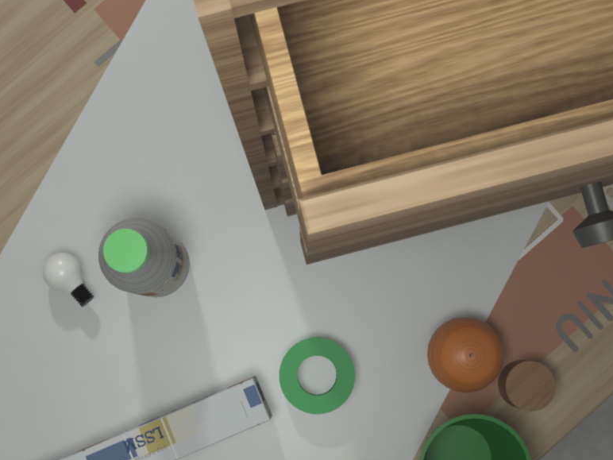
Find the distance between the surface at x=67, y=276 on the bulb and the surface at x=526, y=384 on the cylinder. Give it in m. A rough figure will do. 0.38 metres
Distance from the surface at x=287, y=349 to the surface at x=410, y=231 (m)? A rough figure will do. 0.39 metres
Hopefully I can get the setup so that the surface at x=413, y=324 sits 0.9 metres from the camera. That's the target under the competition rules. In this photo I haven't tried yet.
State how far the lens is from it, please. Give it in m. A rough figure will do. 0.87 metres
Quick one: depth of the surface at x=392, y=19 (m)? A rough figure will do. 0.44 metres
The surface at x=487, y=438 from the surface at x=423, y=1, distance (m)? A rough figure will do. 0.49 metres
